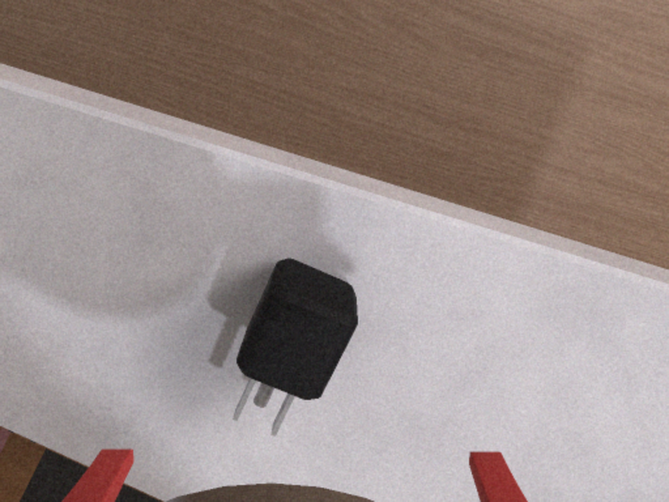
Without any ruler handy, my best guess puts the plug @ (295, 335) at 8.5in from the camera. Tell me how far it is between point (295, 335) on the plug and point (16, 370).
4.2in.

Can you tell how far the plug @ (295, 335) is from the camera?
6.9in.

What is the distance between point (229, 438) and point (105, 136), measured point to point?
4.3in.

